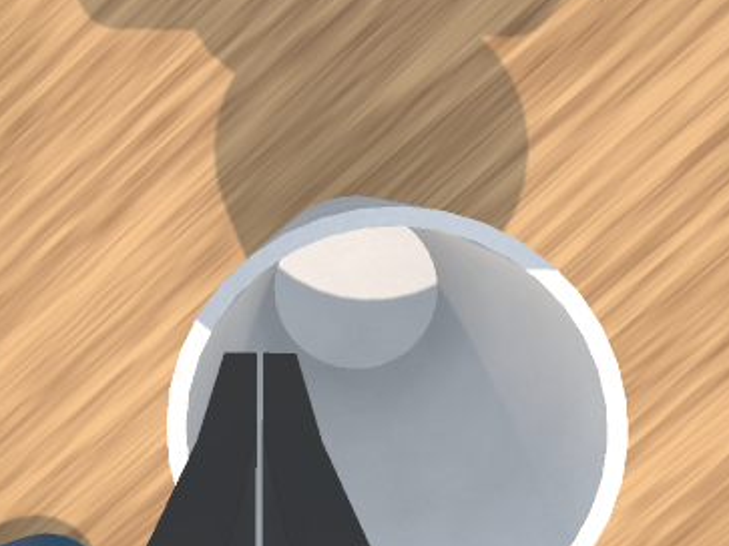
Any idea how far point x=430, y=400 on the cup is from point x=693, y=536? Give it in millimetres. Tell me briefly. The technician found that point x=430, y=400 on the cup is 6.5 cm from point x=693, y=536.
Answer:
Measured in 3D, the distance from point x=430, y=400 on the cup to point x=693, y=536 is 65 mm.
